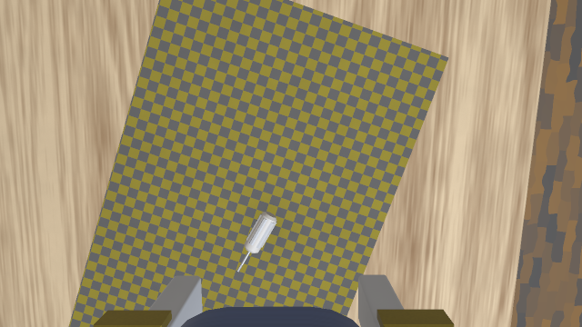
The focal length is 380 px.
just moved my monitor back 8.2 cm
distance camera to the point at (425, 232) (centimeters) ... 47
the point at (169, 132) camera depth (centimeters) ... 45
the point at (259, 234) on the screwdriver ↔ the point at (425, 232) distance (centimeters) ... 20
